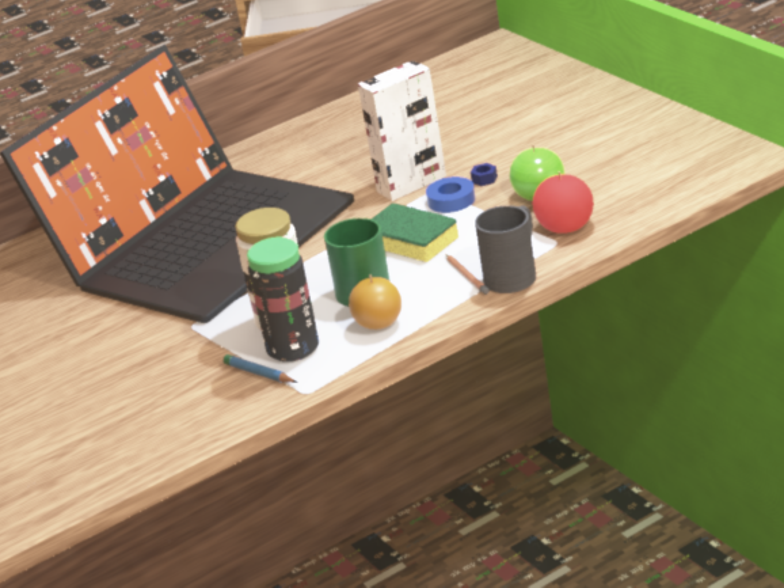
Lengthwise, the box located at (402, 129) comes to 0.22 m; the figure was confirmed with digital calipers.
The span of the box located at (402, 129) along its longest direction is 0.22 m.
